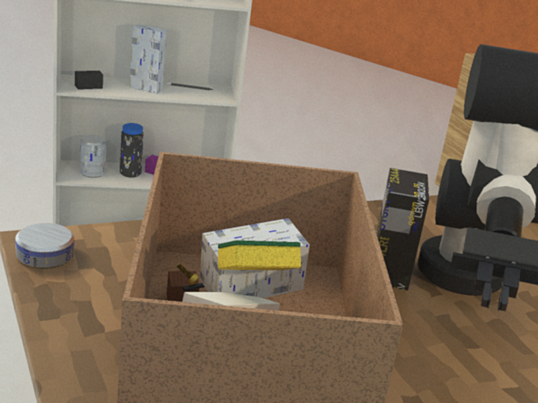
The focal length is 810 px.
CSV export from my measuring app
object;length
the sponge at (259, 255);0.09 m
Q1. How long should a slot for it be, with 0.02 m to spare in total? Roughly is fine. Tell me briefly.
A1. That would be 0.11 m.

